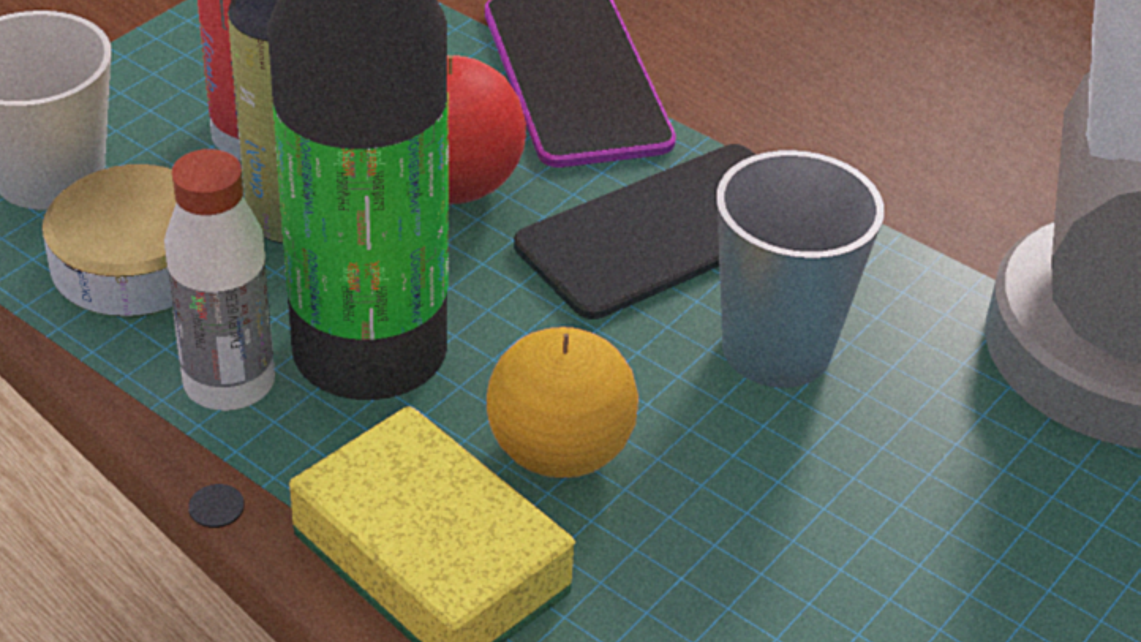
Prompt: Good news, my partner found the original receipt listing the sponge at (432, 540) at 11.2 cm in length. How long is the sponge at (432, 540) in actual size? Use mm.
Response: 112

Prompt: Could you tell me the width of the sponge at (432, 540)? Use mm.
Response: 76

